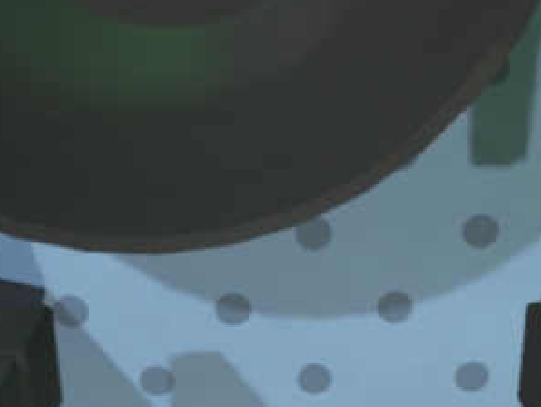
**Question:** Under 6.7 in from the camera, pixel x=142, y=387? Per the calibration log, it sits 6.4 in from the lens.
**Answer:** yes

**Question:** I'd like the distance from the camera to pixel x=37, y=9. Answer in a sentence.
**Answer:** Measured from the camera, pixel x=37, y=9 is 5 in away.

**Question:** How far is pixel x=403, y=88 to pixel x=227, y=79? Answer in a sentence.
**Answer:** The vector from pixel x=403, y=88 to pixel x=227, y=79 has a length of 1.2 in.

